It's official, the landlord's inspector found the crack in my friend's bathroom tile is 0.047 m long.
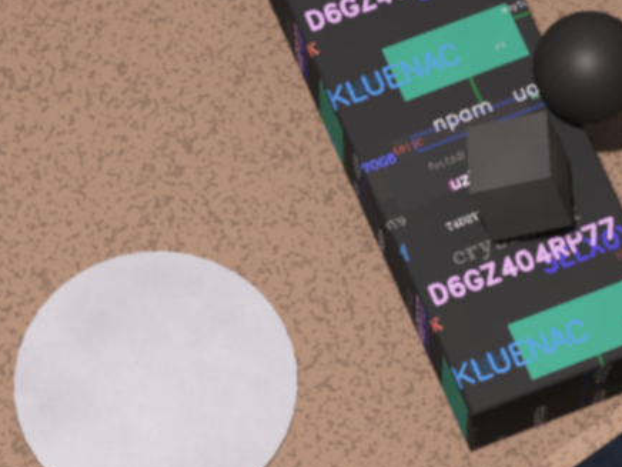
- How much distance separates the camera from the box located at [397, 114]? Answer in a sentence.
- The camera is separated from the box located at [397, 114] by 1.55 m.
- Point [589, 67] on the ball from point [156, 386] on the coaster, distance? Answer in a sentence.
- The direct distance between point [589, 67] on the ball and point [156, 386] on the coaster works out to 0.19 m.
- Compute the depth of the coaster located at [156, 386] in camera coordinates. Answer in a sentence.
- Relative to the camera, the coaster located at [156, 386] sits at a depth of 1.54 m.
